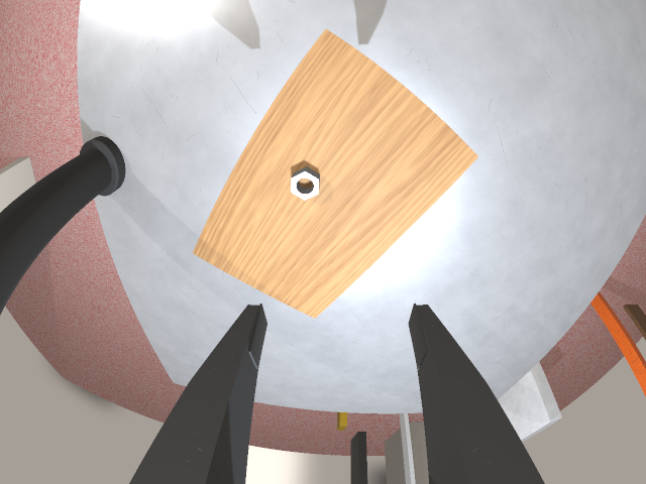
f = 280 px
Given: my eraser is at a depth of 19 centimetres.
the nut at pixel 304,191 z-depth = 33.6 centimetres.
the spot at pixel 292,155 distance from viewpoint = 32 centimetres.
